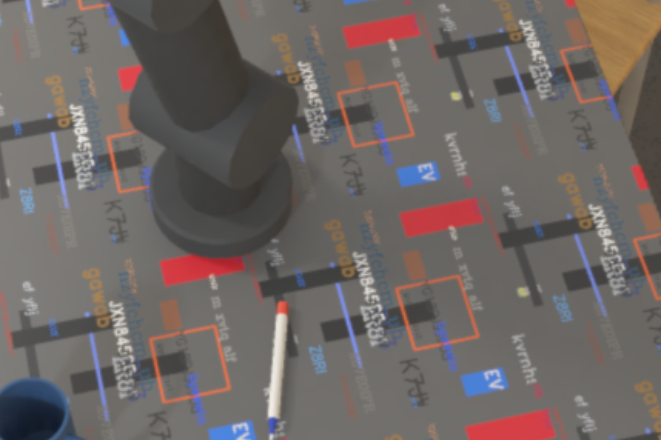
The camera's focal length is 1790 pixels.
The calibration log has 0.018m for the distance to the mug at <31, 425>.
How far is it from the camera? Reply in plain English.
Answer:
0.018m can't be right. It looks like about 1.64m.
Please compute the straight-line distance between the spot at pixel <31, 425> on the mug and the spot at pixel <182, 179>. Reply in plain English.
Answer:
That's roughly 0.28m.
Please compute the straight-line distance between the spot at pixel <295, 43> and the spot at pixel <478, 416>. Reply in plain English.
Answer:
About 0.47m.
